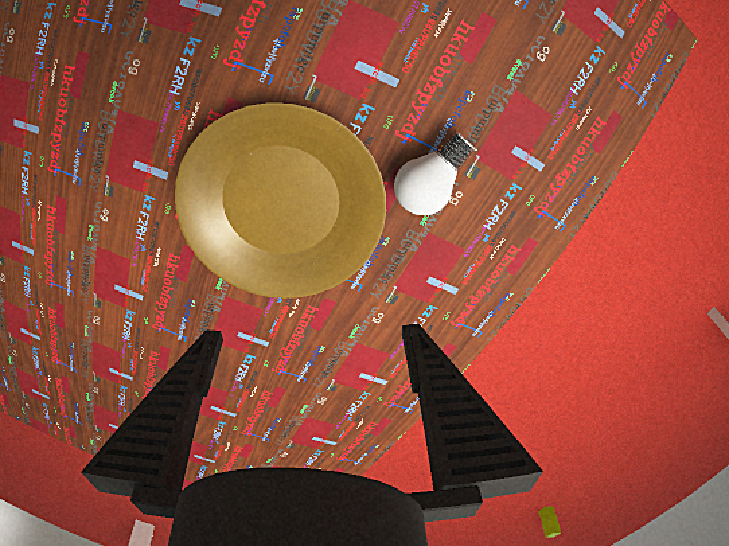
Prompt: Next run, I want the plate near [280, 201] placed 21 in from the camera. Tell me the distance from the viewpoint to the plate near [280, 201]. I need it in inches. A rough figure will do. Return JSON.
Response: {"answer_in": 15}

